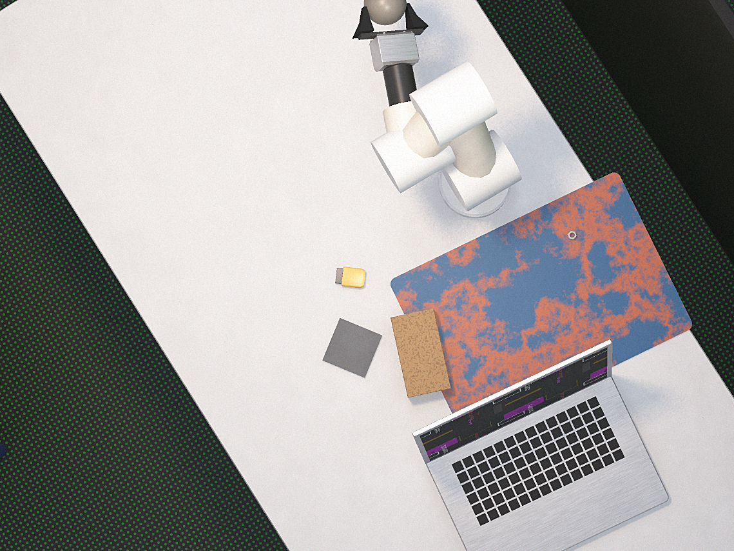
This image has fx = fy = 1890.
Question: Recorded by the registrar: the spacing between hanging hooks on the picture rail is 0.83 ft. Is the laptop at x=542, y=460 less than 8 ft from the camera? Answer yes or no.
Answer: no

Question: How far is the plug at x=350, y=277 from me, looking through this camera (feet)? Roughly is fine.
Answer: I'd say 10 ft.

